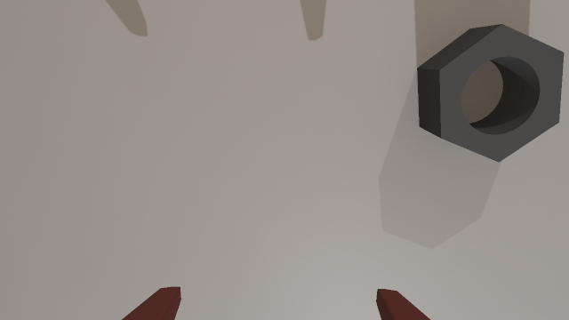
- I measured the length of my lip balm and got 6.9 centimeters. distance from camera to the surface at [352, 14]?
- 12.9 centimeters.
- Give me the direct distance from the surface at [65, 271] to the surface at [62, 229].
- 2 centimeters.
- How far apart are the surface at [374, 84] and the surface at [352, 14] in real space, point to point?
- 2.6 centimeters.
